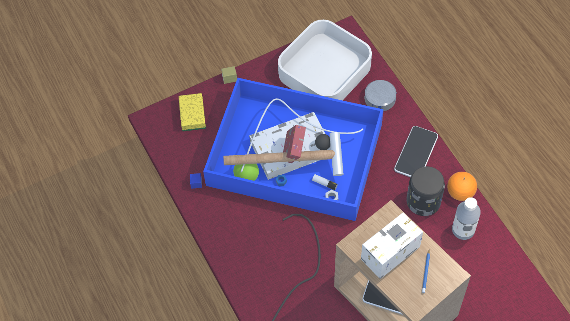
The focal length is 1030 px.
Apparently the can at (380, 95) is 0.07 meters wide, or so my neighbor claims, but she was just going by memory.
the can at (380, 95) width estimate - 0.08 meters
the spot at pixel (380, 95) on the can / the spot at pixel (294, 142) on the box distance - 0.32 meters
